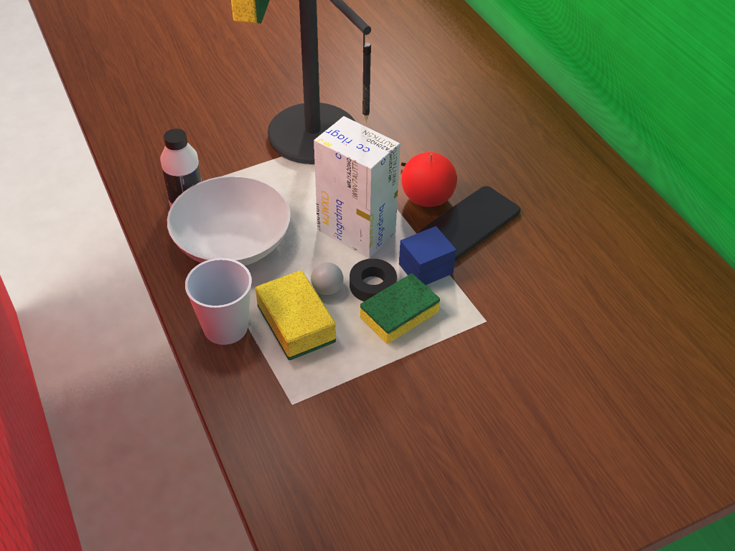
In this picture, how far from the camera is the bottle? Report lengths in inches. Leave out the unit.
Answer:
48
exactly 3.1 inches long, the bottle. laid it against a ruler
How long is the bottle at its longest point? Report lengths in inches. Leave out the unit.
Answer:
3.1
